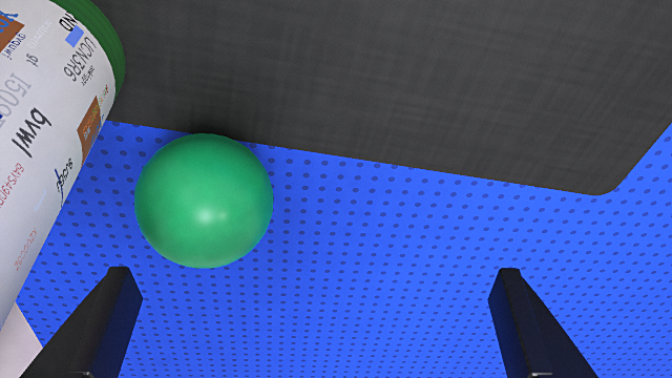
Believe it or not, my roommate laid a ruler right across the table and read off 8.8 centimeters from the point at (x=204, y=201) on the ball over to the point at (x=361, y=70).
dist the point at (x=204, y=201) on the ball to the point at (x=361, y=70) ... 8.8 centimeters
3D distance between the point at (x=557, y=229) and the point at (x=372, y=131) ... 13.9 centimeters
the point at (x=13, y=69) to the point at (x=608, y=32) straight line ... 22.3 centimeters
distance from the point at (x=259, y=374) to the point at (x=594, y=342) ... 27.1 centimeters
